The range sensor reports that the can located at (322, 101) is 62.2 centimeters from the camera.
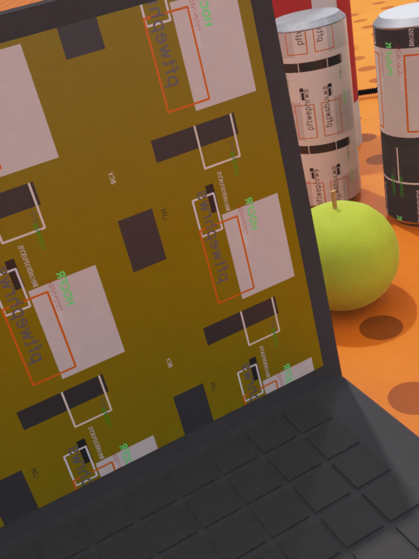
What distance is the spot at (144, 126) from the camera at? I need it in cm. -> 33 centimeters
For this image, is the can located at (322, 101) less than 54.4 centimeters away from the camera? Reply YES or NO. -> NO
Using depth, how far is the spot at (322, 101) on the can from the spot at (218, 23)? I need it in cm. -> 31 centimeters
